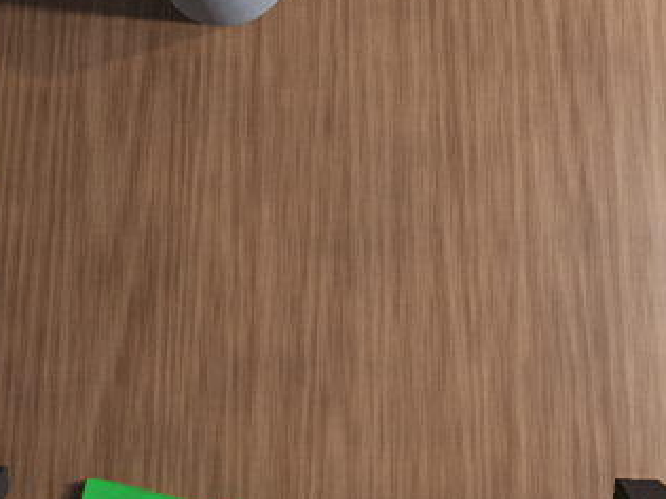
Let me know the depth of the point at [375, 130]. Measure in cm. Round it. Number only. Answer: 48
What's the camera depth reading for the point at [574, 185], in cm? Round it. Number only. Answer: 46
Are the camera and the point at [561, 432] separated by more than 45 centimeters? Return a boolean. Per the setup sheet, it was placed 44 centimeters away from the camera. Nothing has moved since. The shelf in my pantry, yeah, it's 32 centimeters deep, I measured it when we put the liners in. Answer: False.
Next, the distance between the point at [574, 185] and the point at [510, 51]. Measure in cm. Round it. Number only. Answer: 7
